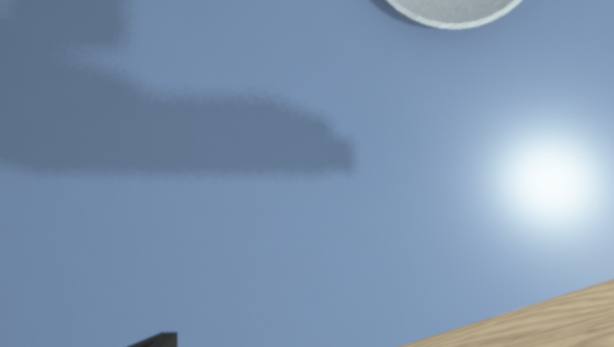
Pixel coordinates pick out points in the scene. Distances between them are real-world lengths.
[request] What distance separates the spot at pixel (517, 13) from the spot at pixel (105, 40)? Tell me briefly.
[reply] About 230 millimetres apart.
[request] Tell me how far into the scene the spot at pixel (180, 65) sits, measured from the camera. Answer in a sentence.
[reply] I'd say 301 millimetres.
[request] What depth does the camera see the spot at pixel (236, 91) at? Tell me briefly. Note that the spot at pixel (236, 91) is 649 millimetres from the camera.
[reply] 649 millimetres.
